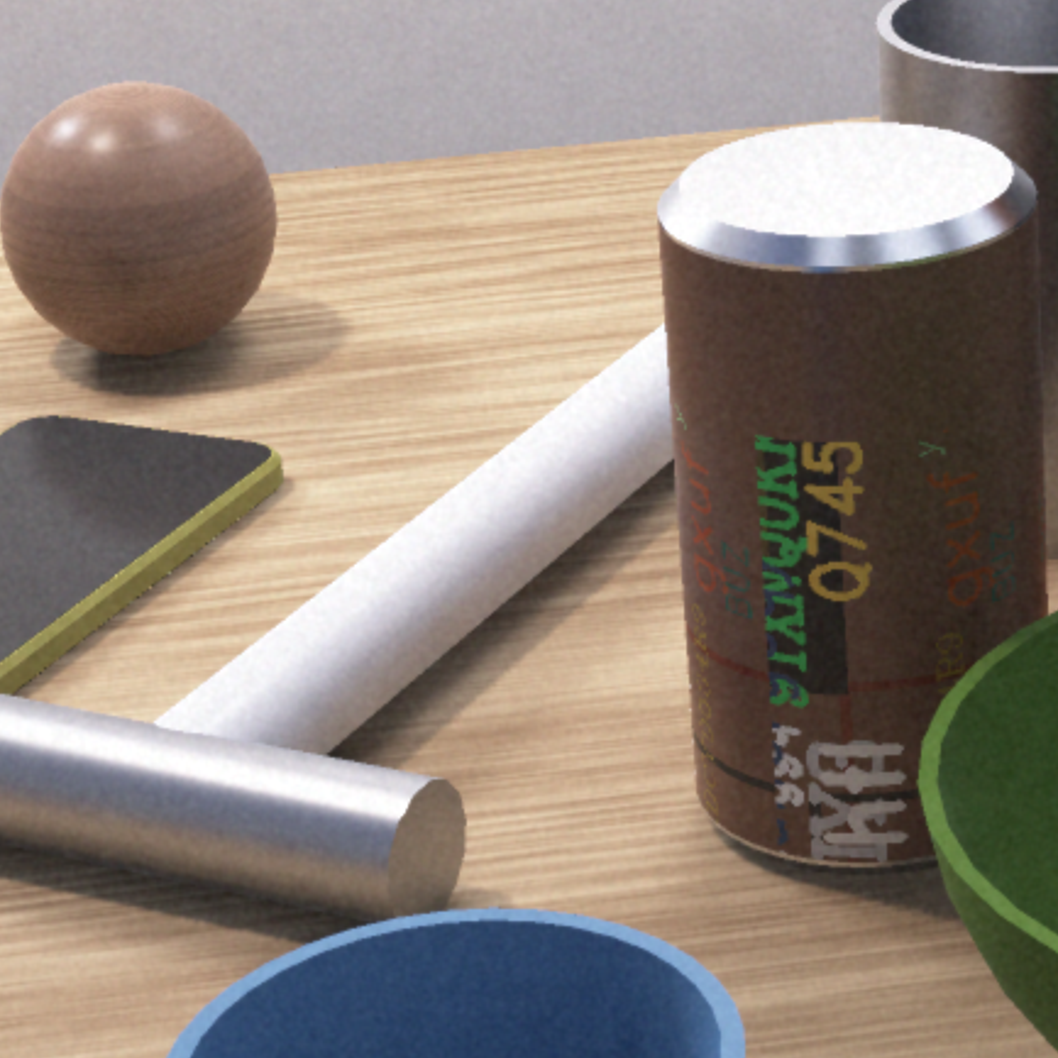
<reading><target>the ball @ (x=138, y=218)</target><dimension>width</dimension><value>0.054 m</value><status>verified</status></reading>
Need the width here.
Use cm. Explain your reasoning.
Physical size ≈ 5.4 cm, as given
Answer: 5.4 cm
